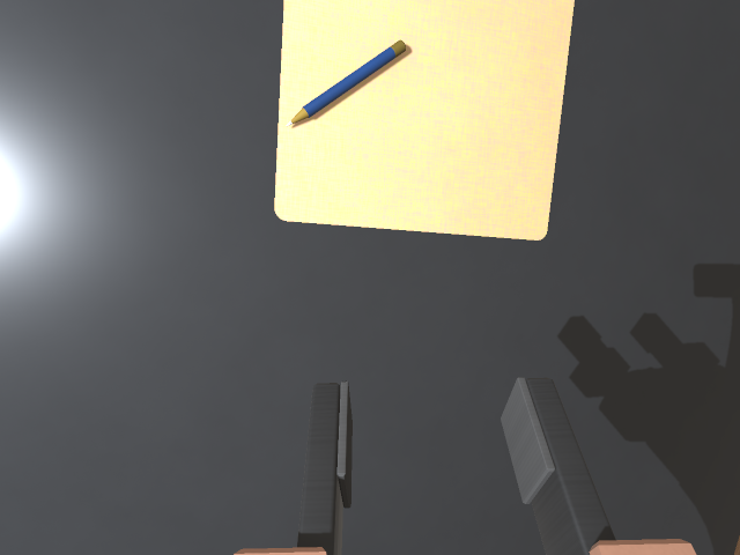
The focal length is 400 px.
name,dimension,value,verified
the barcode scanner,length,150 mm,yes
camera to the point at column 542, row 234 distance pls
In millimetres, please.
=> 403 mm.
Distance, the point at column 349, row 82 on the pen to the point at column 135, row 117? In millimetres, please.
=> 166 mm.
